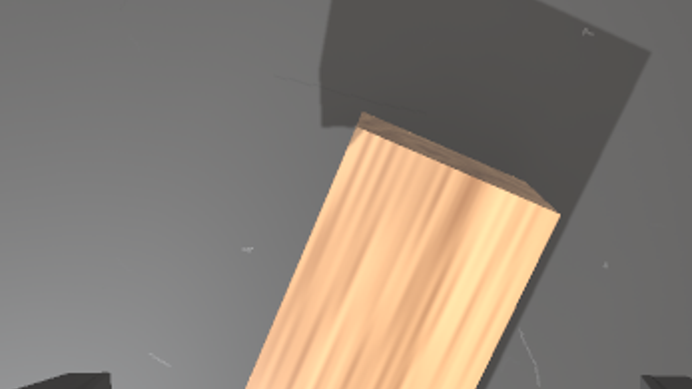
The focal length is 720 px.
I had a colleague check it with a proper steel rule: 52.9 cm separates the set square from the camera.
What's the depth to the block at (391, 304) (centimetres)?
16.7 cm

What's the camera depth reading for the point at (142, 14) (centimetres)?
19.9 cm

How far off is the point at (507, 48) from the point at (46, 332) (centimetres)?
15.6 cm

